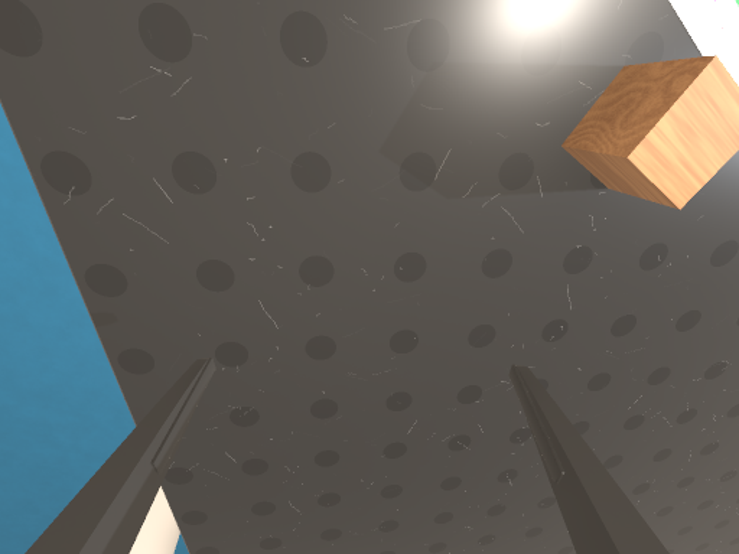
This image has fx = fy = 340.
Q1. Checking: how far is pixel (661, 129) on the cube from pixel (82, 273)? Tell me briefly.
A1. Roughly 9.1 inches in a straight line.

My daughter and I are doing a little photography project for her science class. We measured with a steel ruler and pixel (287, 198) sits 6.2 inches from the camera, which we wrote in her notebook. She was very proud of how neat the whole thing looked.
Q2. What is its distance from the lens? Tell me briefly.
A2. 6.2 inches.

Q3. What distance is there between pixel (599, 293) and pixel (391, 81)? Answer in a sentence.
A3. It comes to 6.9 inches.

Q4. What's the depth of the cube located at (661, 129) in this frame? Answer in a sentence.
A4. The depth is 5 inches.

